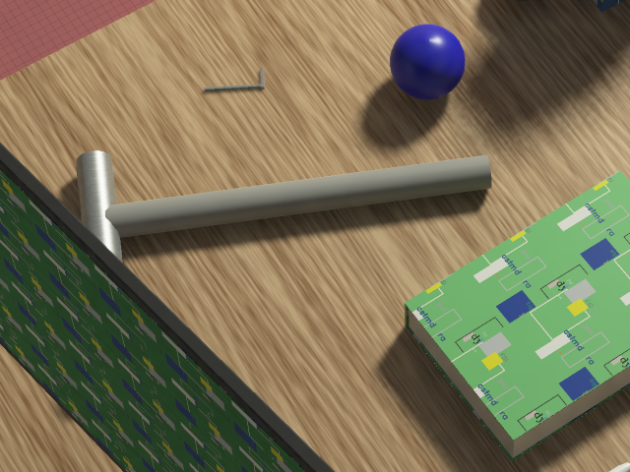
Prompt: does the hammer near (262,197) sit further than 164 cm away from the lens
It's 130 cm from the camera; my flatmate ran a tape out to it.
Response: no

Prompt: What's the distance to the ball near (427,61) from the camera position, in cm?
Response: 132

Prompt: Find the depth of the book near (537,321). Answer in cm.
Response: 125

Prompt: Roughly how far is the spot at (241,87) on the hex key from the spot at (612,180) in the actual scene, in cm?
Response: 22

